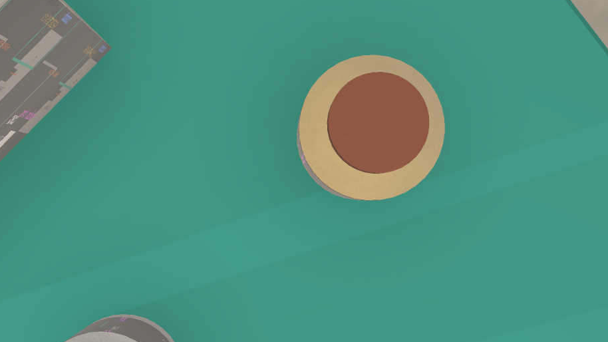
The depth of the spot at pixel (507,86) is 61 cm.
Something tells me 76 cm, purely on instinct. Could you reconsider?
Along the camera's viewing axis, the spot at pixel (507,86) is 61 cm out.
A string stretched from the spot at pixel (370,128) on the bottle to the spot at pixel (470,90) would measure 13 cm.
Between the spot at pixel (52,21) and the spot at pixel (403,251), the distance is 18 cm.
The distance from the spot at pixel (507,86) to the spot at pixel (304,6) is 8 cm.
